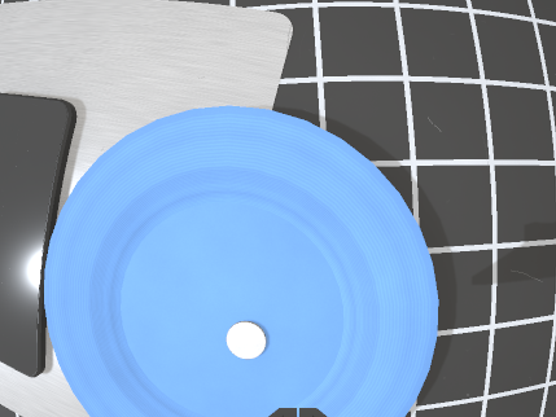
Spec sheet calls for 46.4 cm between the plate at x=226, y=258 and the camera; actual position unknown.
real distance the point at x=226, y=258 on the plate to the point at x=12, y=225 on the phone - 12.6 cm.
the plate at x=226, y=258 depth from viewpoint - 17.3 cm.
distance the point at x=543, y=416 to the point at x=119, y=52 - 31.6 cm.
